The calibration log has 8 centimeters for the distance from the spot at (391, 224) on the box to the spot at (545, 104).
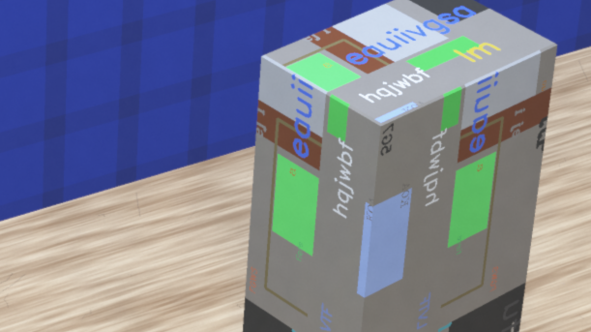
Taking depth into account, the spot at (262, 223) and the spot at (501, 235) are 9 centimeters apart.
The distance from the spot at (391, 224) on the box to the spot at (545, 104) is 8 centimeters.
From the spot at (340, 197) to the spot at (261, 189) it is 4 centimeters.
